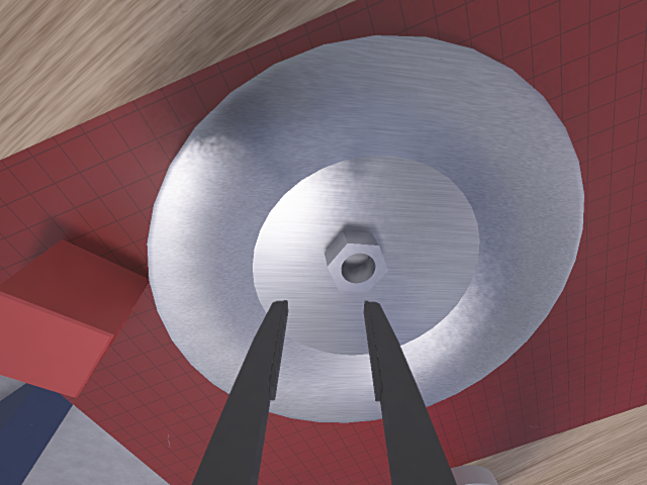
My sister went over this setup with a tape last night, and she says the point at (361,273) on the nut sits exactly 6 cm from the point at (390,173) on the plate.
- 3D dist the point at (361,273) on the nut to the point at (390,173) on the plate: 6 cm
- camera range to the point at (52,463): 131 cm
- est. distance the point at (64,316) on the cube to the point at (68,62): 11 cm
